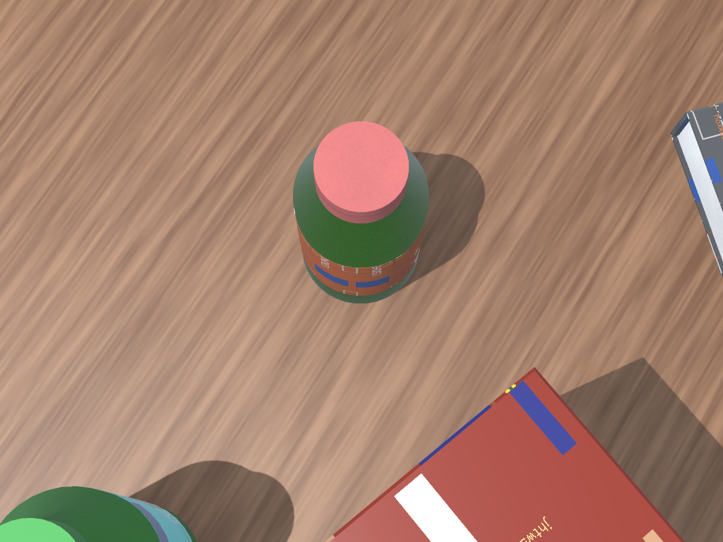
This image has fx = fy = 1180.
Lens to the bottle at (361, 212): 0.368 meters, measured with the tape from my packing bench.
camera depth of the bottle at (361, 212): 0.368 meters
